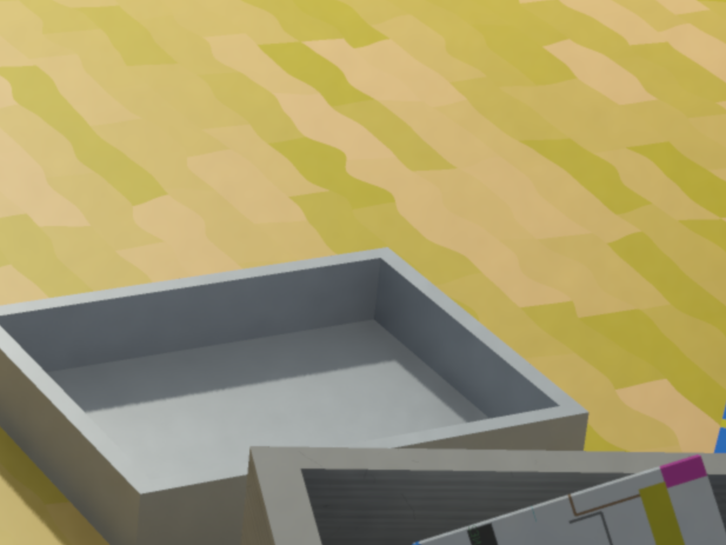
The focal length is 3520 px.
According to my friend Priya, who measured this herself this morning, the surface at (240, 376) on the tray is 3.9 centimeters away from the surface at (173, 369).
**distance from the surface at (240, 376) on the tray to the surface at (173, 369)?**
3.9 centimeters.

